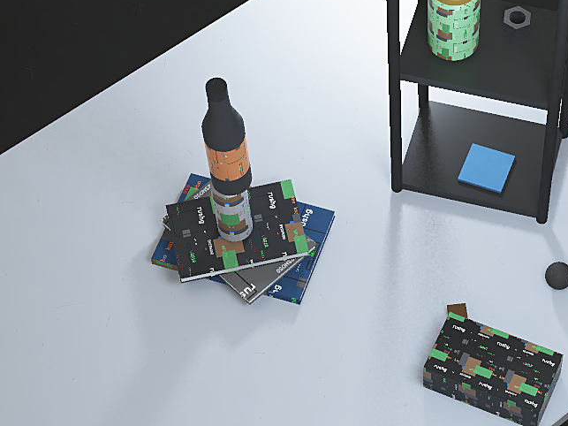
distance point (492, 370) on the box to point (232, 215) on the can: 45 cm
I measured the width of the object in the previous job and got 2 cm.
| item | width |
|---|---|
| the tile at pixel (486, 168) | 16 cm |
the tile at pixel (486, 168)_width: 16 cm
